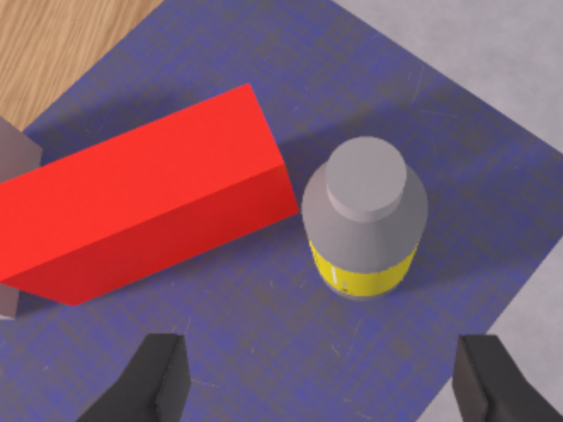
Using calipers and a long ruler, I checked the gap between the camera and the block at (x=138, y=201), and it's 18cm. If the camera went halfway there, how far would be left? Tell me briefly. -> It works out to 9cm.
